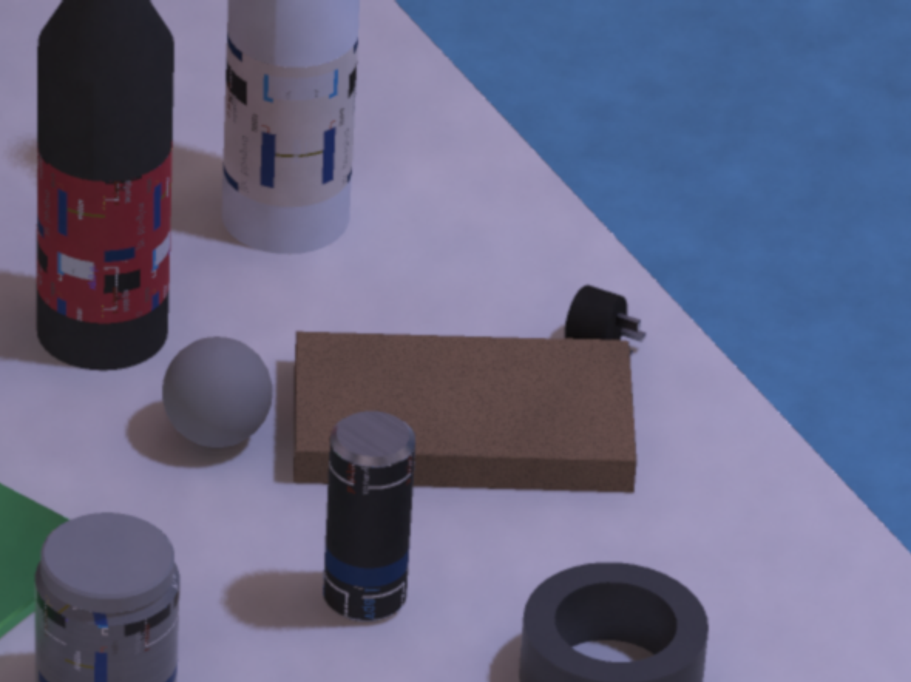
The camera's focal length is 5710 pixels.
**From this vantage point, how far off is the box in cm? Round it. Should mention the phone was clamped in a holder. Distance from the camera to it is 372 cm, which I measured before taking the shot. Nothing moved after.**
372 cm

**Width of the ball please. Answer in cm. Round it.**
~7 cm

